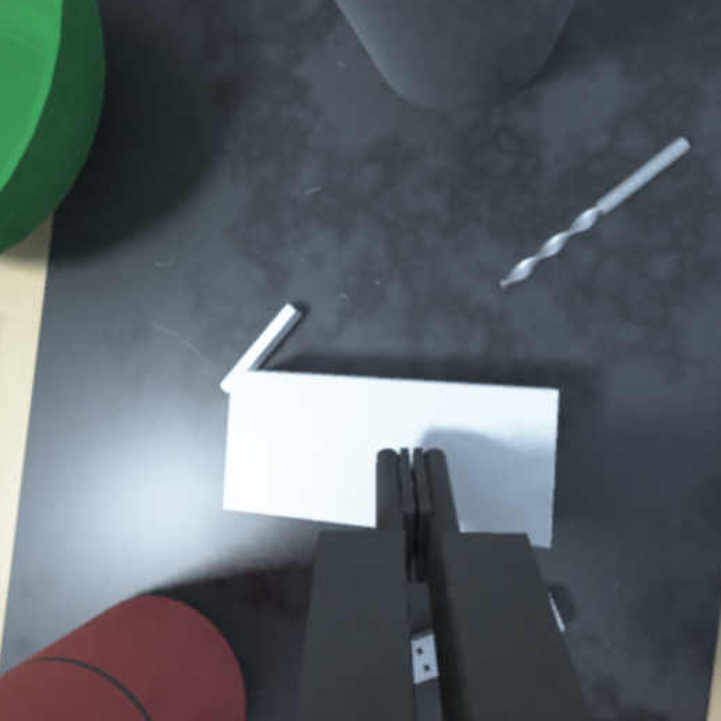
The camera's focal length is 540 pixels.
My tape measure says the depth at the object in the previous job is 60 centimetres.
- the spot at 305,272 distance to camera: 18.4 centimetres
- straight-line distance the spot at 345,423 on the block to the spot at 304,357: 3.7 centimetres
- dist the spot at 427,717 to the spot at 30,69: 26.7 centimetres
